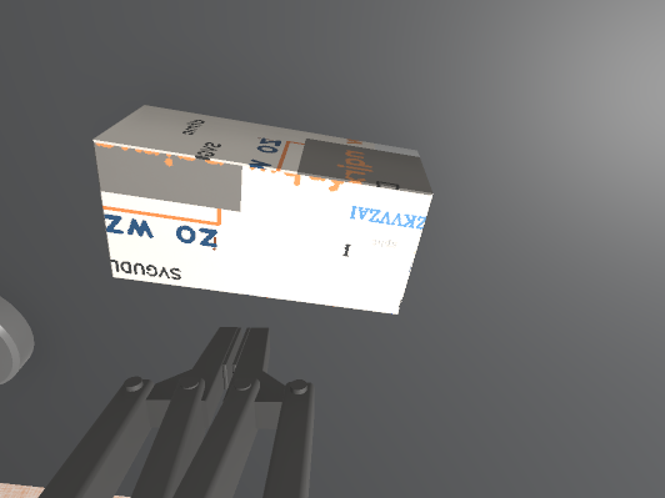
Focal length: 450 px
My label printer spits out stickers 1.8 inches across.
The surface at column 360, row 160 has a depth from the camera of 8.8 inches.
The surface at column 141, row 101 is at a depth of 9.6 inches.
